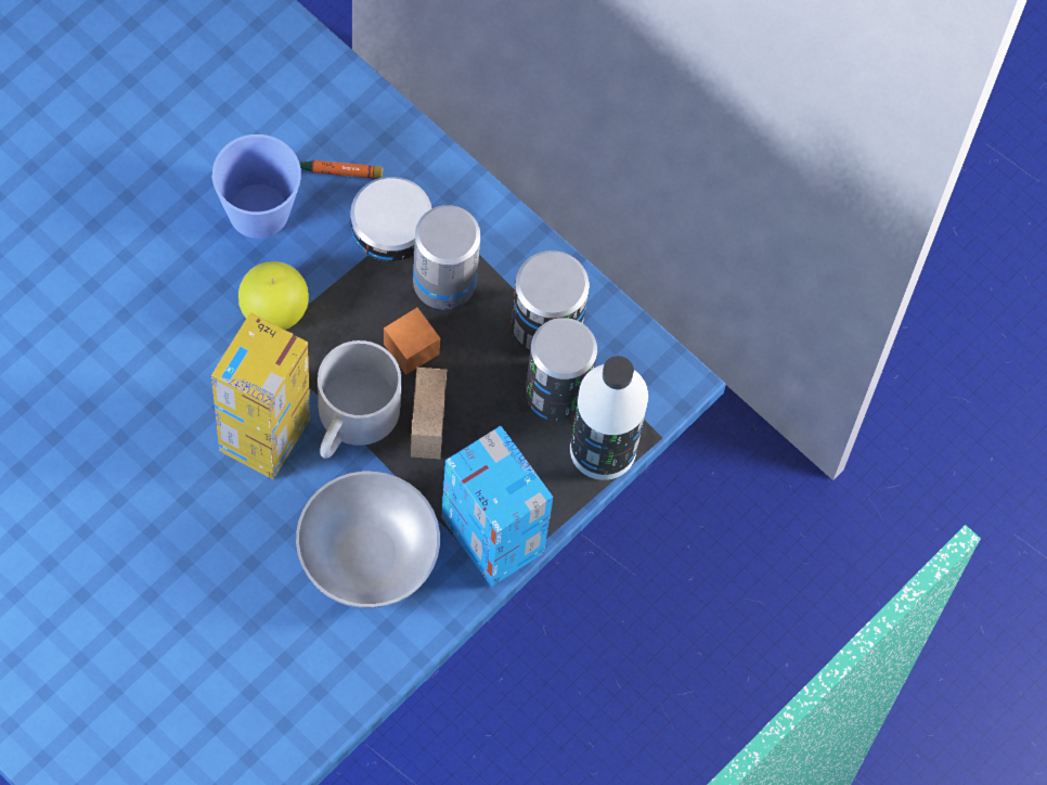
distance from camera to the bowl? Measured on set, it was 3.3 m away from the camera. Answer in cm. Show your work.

Depth = 330.0 cm (from the question)
No estimate is needed, so the answer is 330.0 cm.
